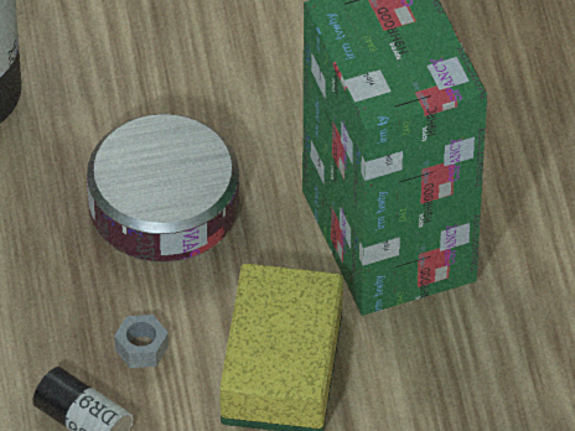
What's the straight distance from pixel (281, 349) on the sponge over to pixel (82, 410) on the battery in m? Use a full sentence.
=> The vector from pixel (281, 349) on the sponge to pixel (82, 410) on the battery has a length of 0.11 m.
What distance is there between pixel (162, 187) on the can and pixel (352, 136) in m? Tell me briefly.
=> Straight-line distance, pixel (162, 187) on the can to pixel (352, 136): 0.15 m.
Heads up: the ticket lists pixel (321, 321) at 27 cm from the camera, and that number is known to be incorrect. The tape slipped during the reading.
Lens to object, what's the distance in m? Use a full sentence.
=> The distance between the lens and pixel (321, 321) is 2.5 m.
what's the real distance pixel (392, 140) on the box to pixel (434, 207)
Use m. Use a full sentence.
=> A string stretched from pixel (392, 140) on the box to pixel (434, 207) would measure 0.07 m.
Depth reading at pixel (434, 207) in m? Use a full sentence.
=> The depth at pixel (434, 207) is 2.49 m.
